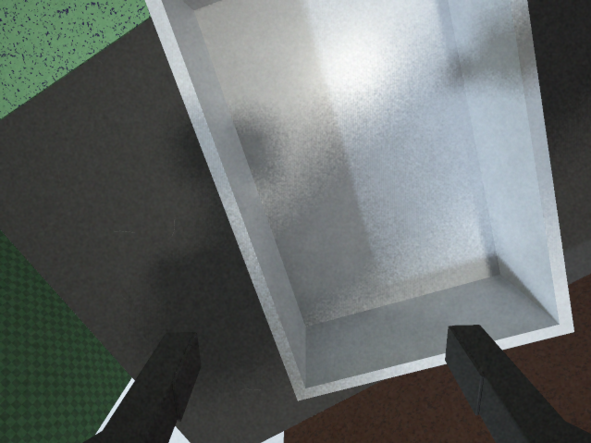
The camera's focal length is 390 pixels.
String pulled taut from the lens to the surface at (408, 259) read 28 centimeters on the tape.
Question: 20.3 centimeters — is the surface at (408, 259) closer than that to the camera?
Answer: No.

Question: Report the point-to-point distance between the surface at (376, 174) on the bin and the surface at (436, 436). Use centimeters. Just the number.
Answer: 28.1

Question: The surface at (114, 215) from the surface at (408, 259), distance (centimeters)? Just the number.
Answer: 21.4

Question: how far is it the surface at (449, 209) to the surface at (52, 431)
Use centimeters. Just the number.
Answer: 59.1

